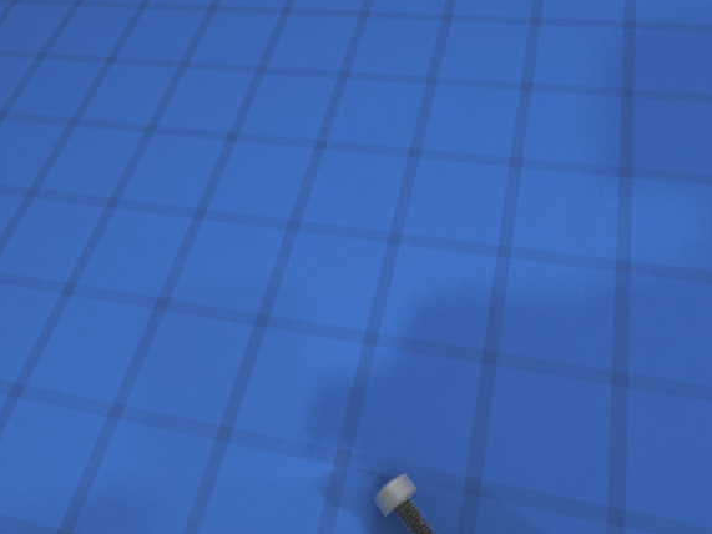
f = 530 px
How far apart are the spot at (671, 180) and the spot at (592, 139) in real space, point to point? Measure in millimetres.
32mm.

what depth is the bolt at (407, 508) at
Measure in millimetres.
142mm.

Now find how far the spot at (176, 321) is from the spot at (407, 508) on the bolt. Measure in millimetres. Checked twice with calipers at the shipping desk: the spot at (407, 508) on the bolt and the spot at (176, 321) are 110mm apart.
110mm.

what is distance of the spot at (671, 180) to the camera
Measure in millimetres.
197mm.

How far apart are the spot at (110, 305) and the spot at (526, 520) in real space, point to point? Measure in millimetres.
170mm.

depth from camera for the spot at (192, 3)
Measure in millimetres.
297mm.

